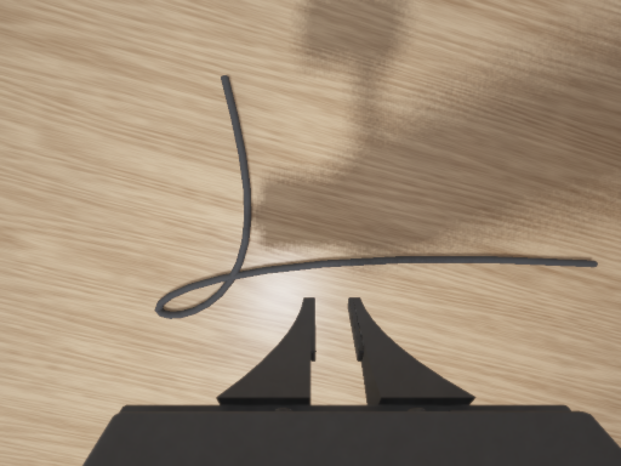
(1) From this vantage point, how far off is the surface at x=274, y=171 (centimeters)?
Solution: 16.3 cm
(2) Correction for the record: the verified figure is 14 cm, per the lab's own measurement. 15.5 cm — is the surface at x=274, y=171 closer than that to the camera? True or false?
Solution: True
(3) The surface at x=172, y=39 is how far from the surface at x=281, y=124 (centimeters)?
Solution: 7.9 cm
